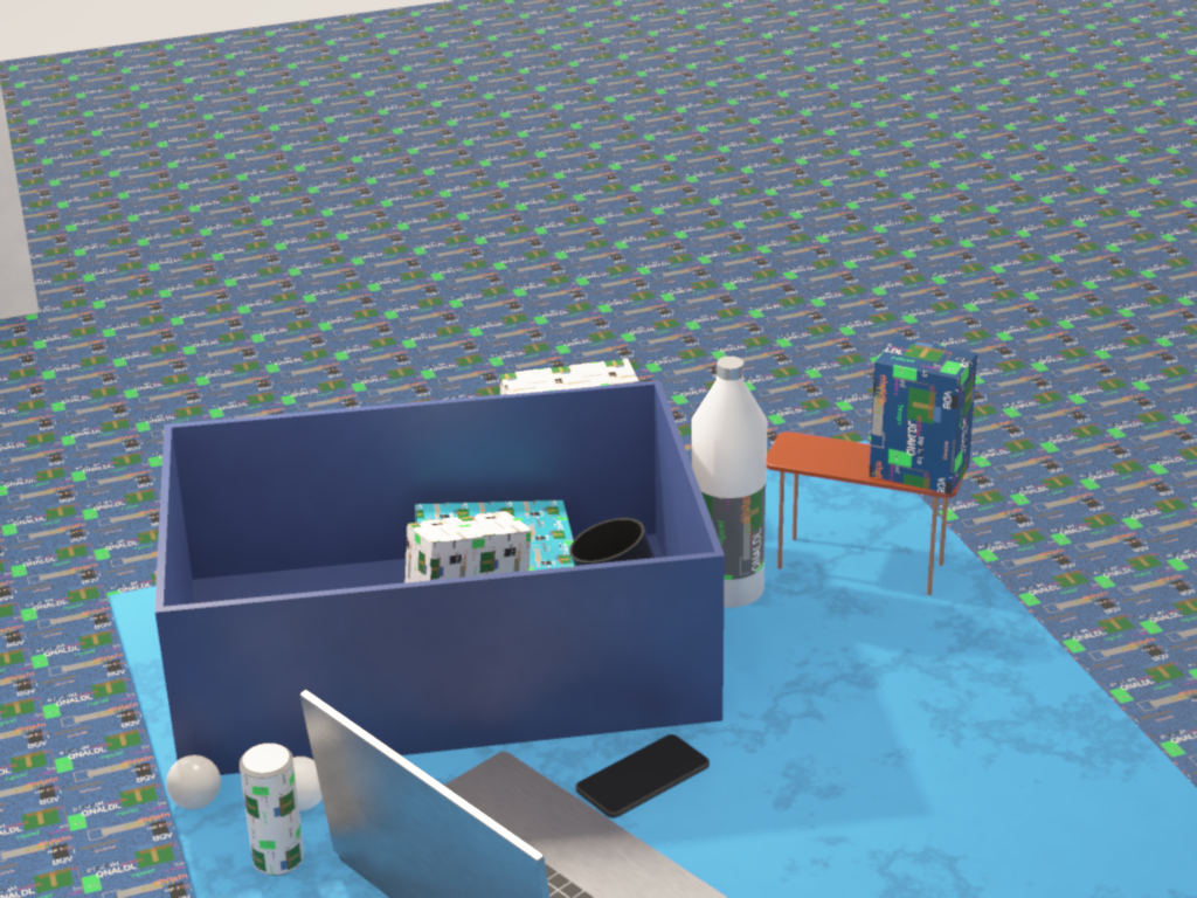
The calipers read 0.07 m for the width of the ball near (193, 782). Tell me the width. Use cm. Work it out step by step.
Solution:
Physical span ≈ 7.0 cm, as given
Answer: 7.0 cm
